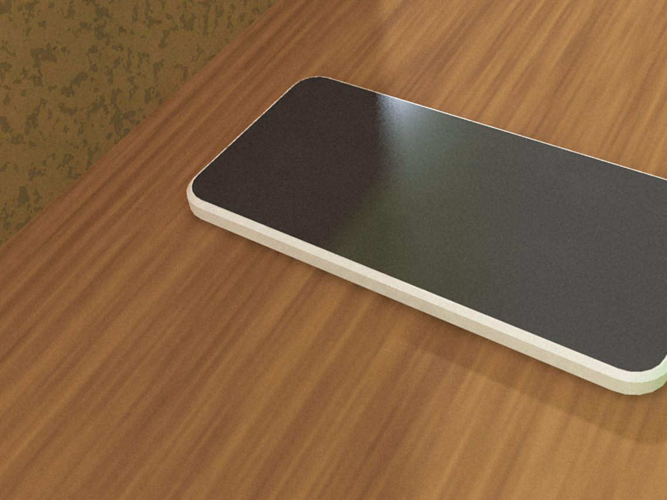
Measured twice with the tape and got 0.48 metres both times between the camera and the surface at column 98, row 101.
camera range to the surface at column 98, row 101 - 0.48 metres
